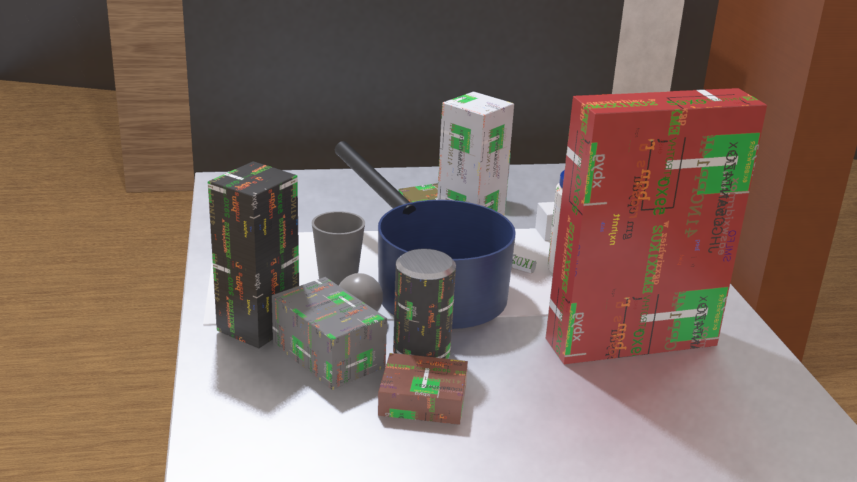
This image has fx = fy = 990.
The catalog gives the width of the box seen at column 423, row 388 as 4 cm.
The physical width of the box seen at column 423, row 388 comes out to 4 cm.
